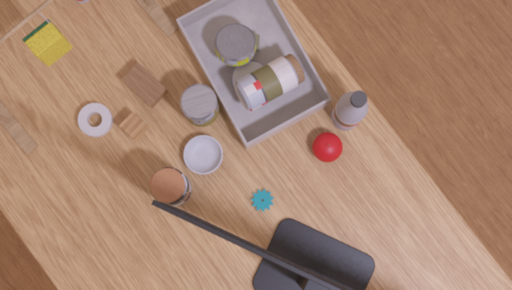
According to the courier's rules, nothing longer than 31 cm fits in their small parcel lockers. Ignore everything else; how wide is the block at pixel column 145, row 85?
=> 5 cm
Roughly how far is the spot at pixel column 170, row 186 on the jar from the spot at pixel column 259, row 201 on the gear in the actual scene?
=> 22 cm
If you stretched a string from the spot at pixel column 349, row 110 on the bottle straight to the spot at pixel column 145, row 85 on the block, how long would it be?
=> 44 cm
